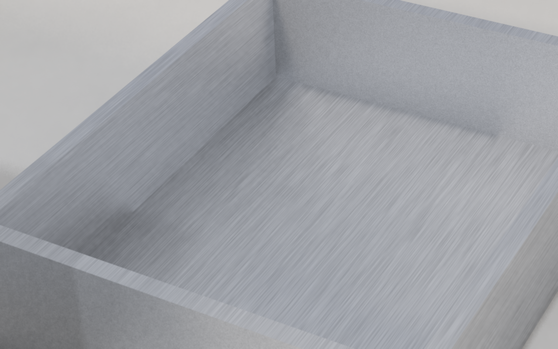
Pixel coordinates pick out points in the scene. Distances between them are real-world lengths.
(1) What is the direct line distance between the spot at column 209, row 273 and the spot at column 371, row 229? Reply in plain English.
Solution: A string stretched from the spot at column 209, row 273 to the spot at column 371, row 229 would measure 7.1 cm.
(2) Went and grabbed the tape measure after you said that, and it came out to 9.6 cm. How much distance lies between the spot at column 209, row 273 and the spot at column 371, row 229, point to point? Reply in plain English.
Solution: The straight-line distance between the spot at column 209, row 273 and the spot at column 371, row 229 is 9.6 cm.
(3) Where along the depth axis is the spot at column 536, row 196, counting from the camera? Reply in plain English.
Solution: Measured from the camera, the spot at column 536, row 196 is 69.6 cm away.
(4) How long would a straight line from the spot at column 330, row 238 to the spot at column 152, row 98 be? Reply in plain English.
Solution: Straight-line distance, the spot at column 330, row 238 to the spot at column 152, row 98: 12.8 cm.
